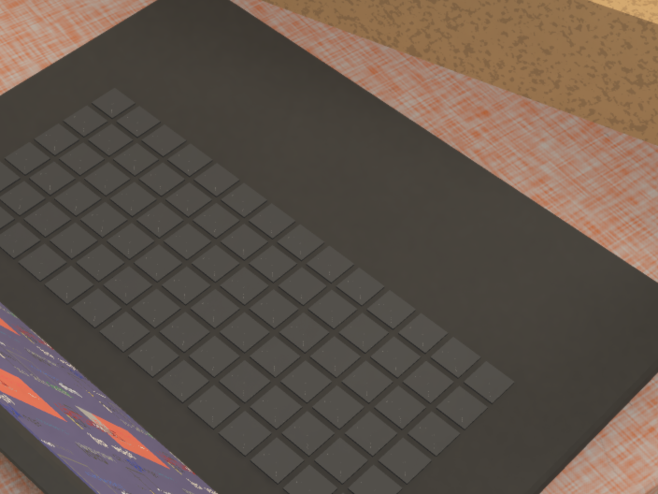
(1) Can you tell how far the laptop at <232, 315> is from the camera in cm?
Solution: The camera is separated from the laptop at <232, 315> by 64.5 centimetres.
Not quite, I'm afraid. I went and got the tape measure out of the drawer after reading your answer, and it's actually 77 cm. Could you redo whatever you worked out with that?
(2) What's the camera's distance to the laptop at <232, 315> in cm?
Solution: Relative to the camera, the laptop at <232, 315> sits at a depth of 77 centimetres.
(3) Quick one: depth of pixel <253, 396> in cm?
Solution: Pixel <253, 396> is at a depth of 73.6 centimetres.
